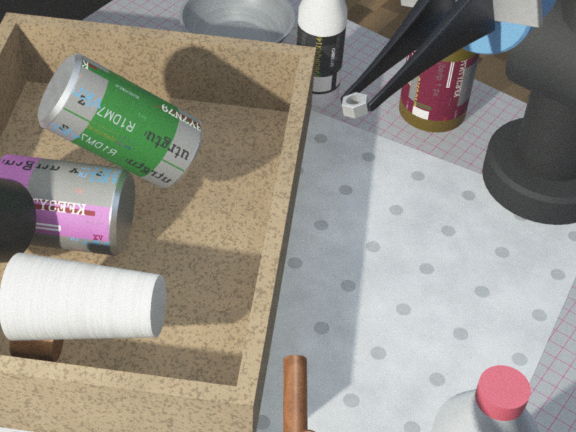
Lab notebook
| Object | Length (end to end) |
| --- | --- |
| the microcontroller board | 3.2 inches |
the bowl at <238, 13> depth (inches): 43.8
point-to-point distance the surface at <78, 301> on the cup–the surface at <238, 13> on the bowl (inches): 19.1
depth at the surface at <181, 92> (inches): 39.9
